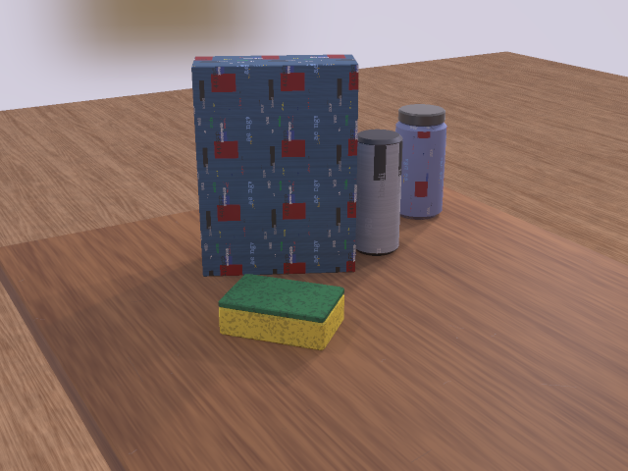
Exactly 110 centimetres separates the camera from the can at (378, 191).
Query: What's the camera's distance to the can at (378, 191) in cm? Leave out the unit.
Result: 110
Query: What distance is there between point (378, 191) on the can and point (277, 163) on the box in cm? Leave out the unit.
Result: 15
